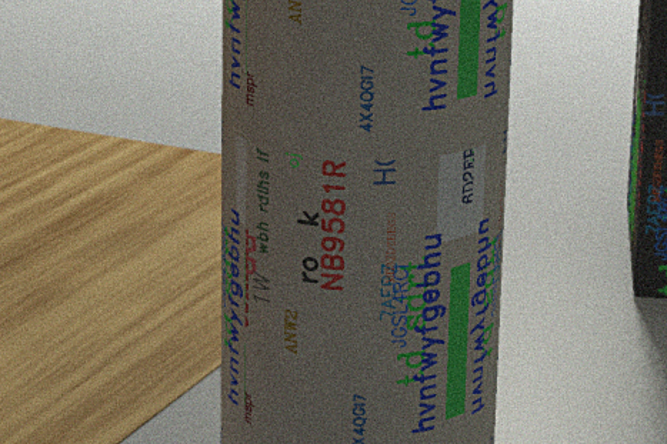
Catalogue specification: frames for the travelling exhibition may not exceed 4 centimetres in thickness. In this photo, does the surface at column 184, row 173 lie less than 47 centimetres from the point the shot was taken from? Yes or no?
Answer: no
